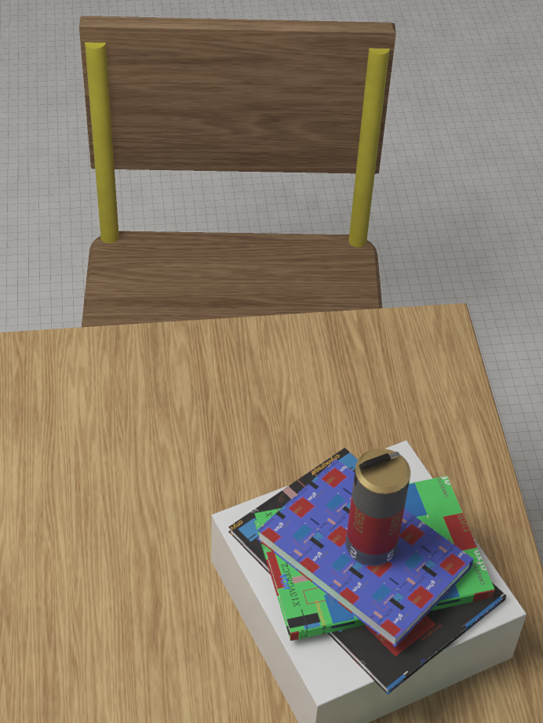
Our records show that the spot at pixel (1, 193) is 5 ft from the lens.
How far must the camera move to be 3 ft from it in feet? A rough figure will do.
2 ft

